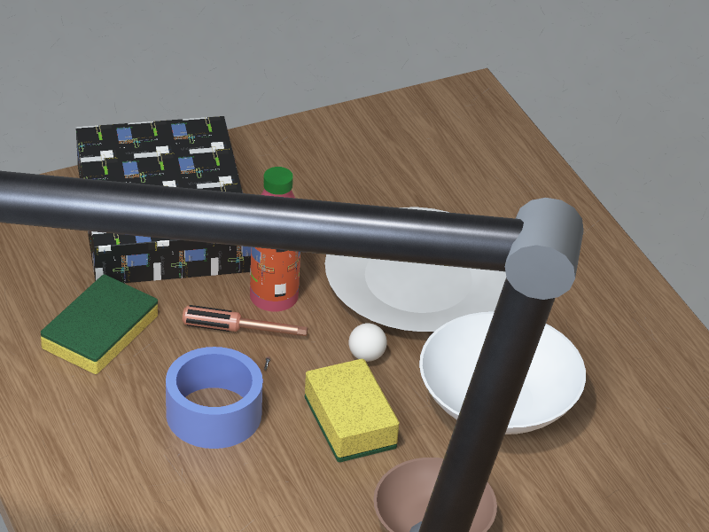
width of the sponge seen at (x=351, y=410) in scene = 0.07 m.
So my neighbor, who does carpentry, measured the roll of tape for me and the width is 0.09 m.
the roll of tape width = 0.09 m.
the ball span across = 0.04 m.
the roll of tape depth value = 1.96 m.
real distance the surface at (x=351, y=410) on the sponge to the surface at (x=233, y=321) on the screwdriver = 0.18 m.
